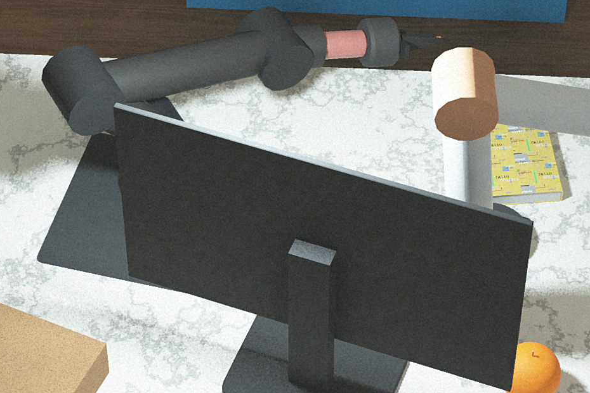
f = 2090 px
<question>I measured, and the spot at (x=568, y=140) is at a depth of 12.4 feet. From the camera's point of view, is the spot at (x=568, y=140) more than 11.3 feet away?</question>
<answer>Yes.</answer>
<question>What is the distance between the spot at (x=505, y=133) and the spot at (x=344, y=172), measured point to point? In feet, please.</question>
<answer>2.6 feet.</answer>
